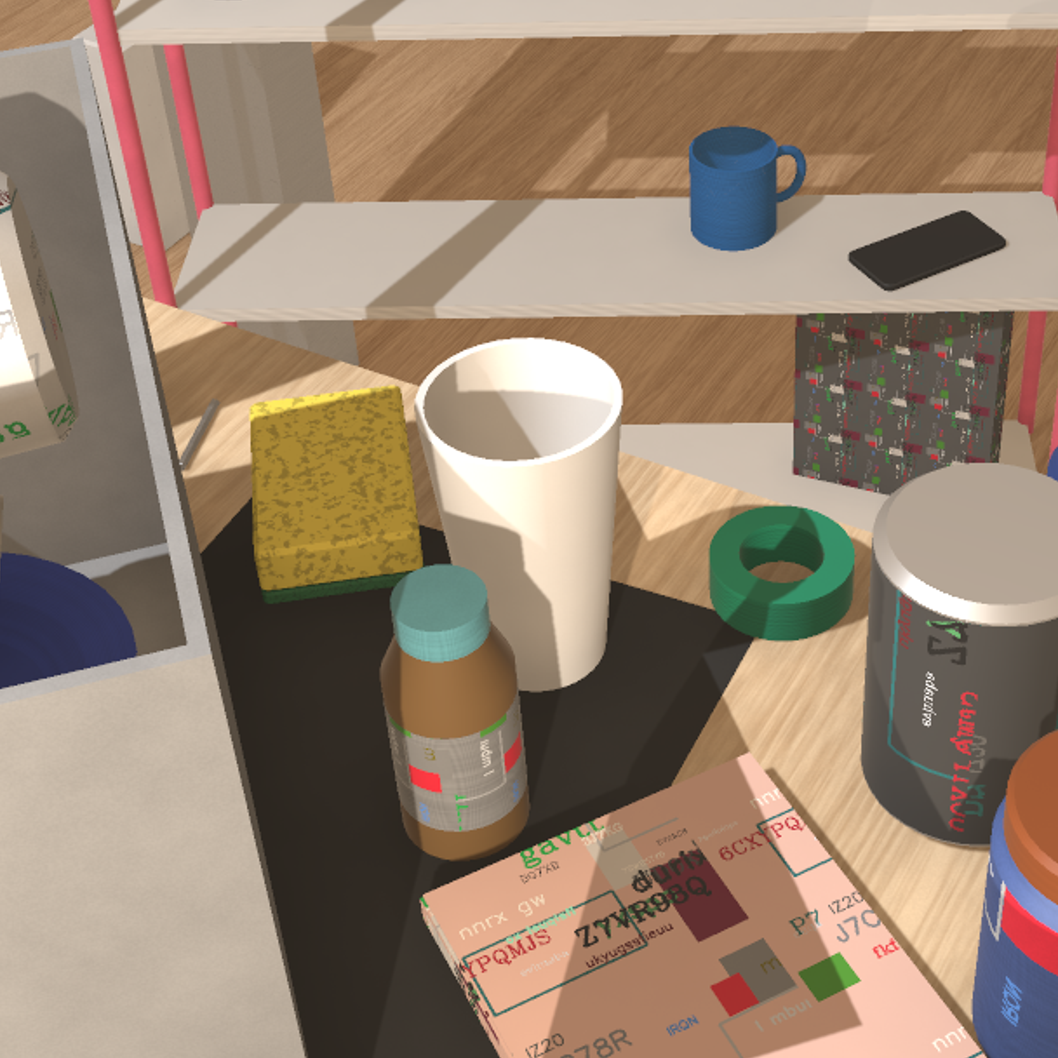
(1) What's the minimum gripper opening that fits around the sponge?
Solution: approx. 6.2 cm
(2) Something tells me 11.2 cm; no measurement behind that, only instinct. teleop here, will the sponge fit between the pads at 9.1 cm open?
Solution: yes
